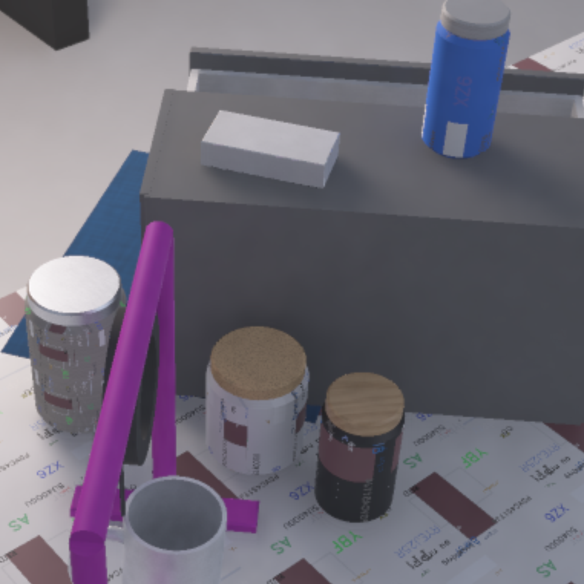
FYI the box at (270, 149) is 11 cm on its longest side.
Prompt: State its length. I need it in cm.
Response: It's 11 cm long.

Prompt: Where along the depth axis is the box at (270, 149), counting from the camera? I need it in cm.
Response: It's 107.5 cm away.

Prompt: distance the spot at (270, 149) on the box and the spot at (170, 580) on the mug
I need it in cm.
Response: It comes to 39.8 cm.

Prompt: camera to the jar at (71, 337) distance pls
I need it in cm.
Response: The depth is 108.3 cm.

